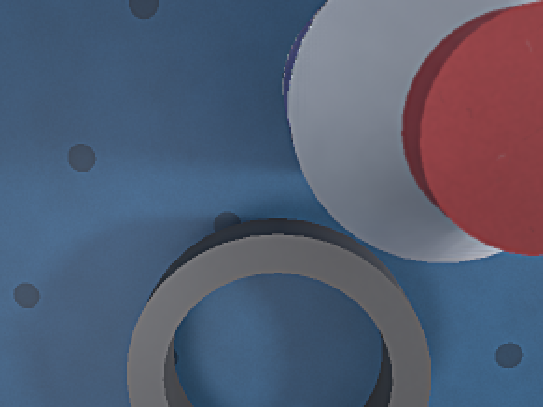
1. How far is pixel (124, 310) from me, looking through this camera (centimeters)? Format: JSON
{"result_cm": 25.8}
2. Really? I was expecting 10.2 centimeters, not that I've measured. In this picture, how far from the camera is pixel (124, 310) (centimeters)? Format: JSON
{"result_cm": 25.8}
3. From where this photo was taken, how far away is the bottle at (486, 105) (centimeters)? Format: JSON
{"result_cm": 8.7}
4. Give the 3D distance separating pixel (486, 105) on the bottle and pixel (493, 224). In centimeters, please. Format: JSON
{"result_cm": 1.4}
